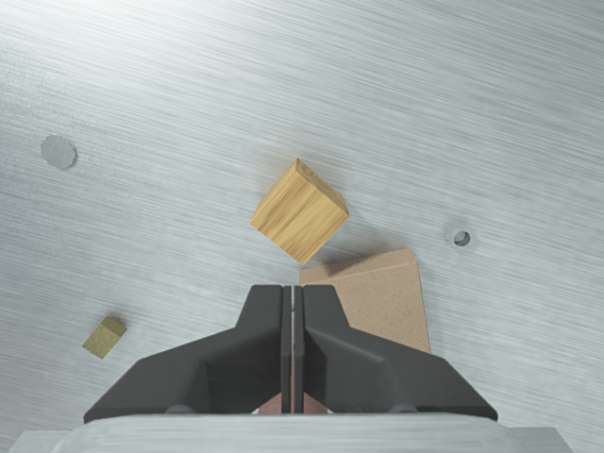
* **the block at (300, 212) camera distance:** 21 centimeters
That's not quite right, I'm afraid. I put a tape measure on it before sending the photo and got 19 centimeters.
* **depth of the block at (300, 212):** 19 centimeters
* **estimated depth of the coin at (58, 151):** 22 centimeters
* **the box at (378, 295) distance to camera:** 22 centimeters
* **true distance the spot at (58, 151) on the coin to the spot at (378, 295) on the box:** 21 centimeters
